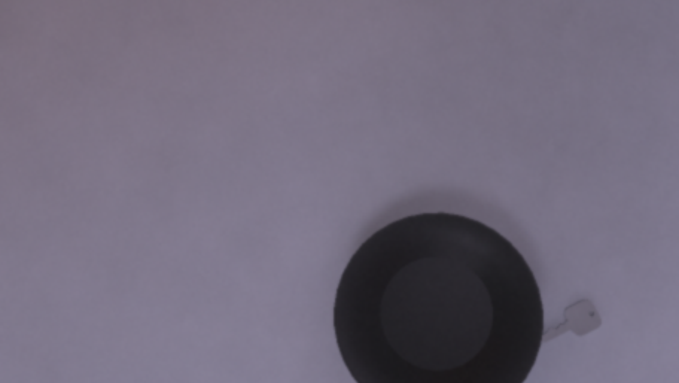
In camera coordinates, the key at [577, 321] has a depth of 34.5 cm.
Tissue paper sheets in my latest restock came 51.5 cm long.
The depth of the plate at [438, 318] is 36.3 cm.
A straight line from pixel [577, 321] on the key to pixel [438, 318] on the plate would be 10.6 cm long.
